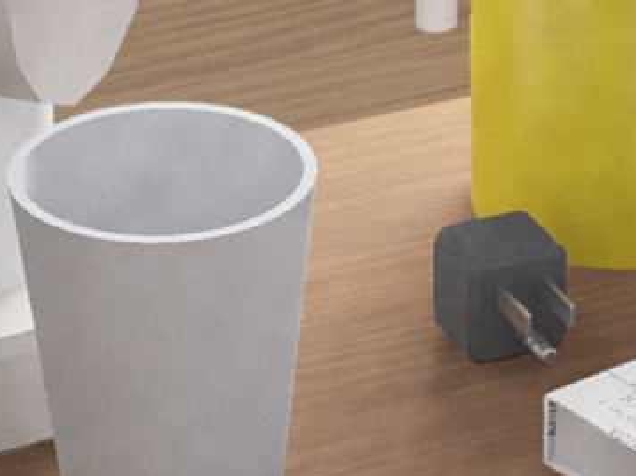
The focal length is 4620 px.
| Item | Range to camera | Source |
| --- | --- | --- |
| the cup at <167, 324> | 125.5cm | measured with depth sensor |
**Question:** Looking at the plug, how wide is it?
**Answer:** 4.1cm

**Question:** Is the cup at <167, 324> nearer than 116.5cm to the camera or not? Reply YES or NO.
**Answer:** NO

